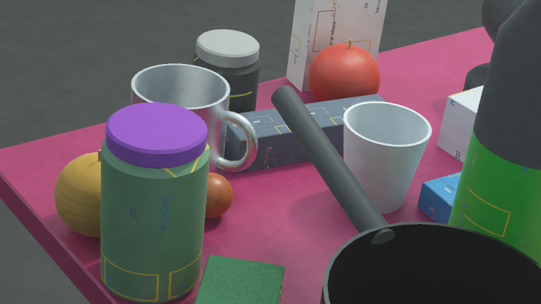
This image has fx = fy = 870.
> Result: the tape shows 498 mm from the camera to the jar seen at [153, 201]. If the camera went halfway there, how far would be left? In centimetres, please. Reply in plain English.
Going by the figure you gave, it's 24.9cm.
